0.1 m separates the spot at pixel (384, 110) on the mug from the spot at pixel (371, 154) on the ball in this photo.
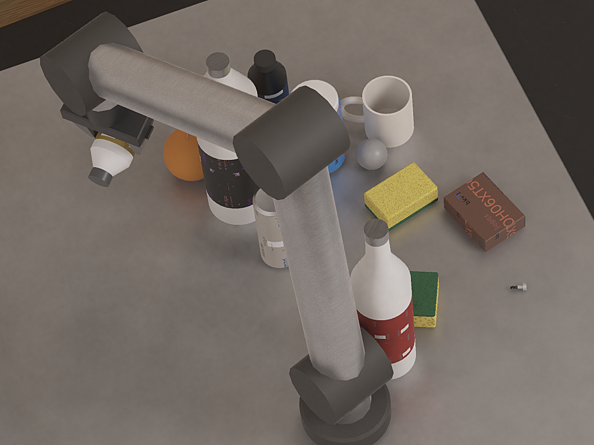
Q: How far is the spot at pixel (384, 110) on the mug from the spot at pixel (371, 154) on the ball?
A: 0.1 m
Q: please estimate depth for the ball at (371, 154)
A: 3.3 m
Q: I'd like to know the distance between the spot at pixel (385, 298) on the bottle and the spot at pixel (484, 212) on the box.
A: 0.3 m
